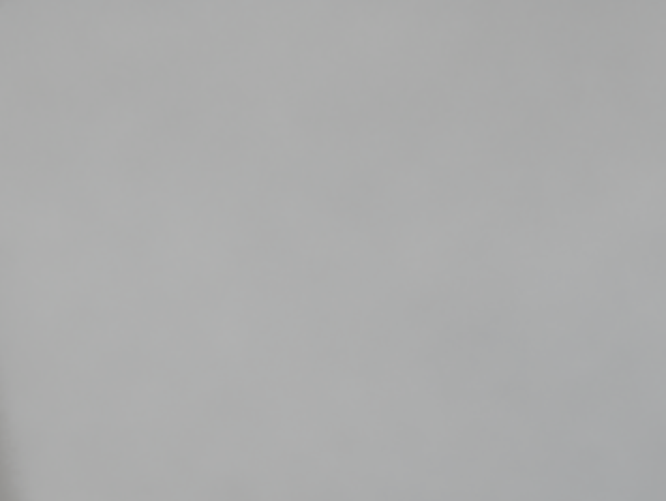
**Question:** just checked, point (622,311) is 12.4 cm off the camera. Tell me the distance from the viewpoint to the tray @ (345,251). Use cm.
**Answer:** It's 12.1 cm away.

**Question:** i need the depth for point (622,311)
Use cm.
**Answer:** According to the information above, 12.4 cm.

